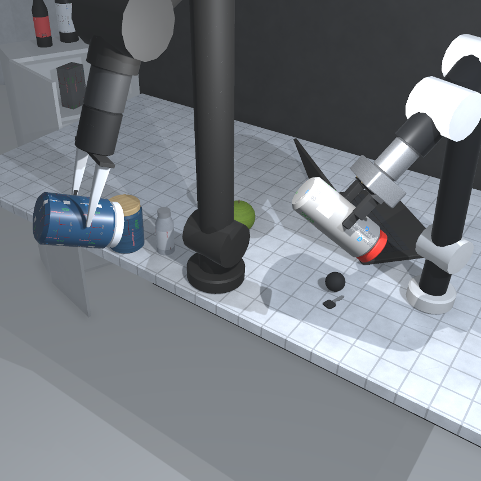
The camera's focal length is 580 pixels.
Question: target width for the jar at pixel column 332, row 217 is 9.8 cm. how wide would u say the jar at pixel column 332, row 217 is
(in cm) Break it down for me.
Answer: Distance from the camera ~ 88.7 cm
Opposite edges: (327, 236), (352, 204)
Size in pixels = sqrt((352 - 327)**2 + (236 - 204)**2) = 41 px
Actual size = distance from the camera * size in pixels / focal length = 88.7 * 41 / 580 = 6.3 cm
